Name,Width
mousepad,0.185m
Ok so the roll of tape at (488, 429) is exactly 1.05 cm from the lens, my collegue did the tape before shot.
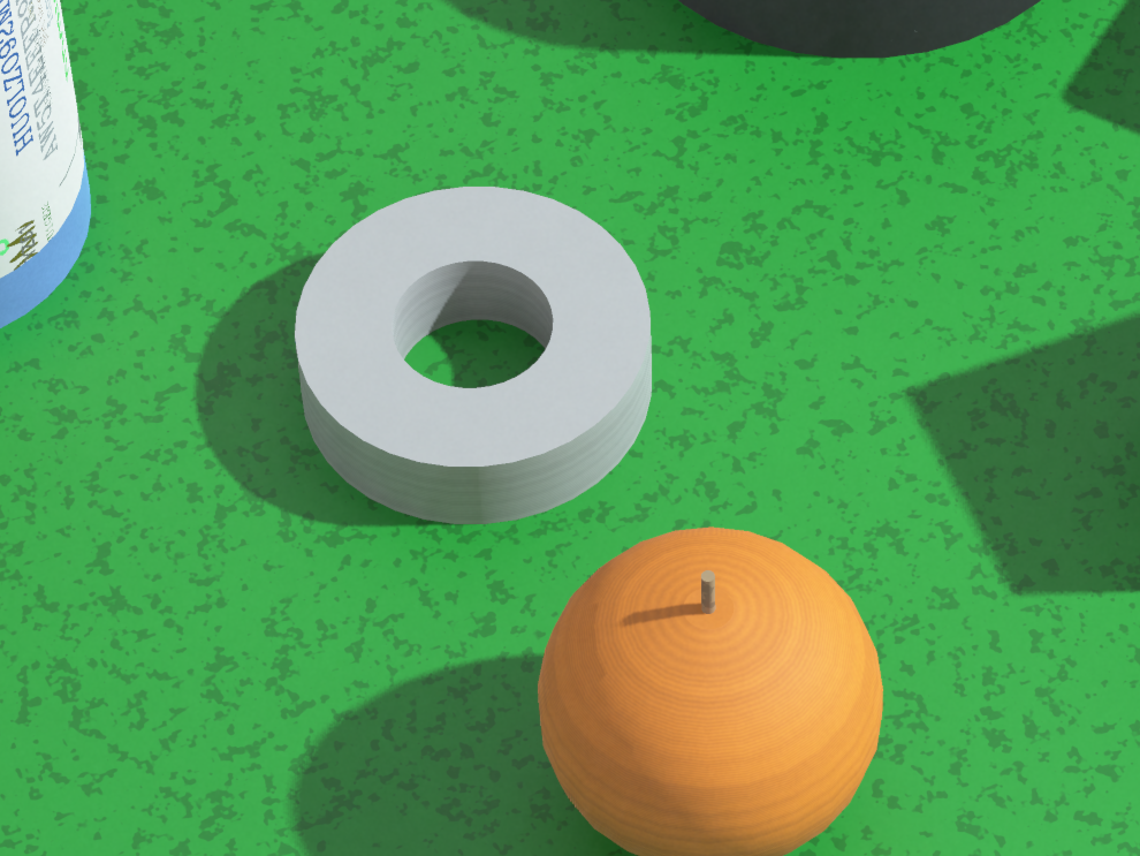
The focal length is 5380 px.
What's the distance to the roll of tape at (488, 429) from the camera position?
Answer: I think there's been a mix-up: it looks like 1.05m, not 1.05 cm.
